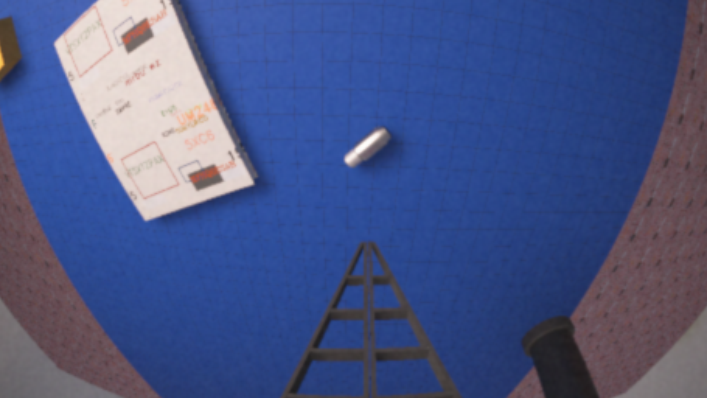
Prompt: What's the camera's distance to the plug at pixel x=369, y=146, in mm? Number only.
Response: 256

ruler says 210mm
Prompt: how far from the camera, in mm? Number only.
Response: 210

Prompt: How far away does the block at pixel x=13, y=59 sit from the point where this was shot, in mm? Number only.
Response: 165

